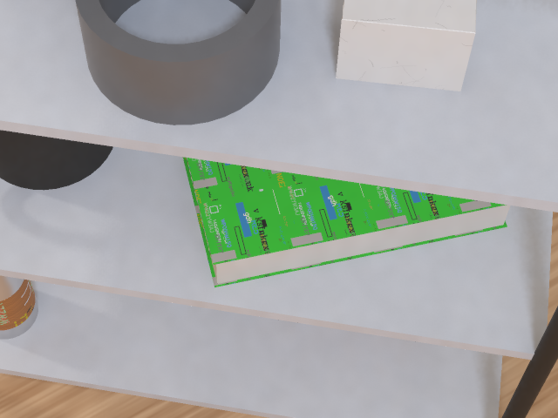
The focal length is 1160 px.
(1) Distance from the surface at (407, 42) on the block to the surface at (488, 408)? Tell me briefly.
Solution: About 36.7 cm, straight-line.
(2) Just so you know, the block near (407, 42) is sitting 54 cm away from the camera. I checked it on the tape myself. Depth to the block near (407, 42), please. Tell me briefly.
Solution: According to the information above, 54 cm.
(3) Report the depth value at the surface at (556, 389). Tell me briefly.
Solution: Depth: 83.9 cm.
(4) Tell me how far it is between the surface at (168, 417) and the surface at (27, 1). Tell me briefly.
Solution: Straight line: 34.6 cm.
